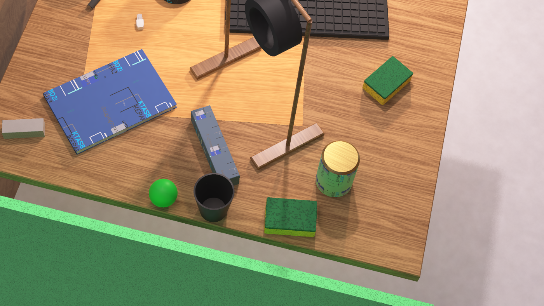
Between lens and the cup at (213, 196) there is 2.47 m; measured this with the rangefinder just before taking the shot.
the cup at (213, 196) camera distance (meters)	2.47
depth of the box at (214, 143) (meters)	2.5
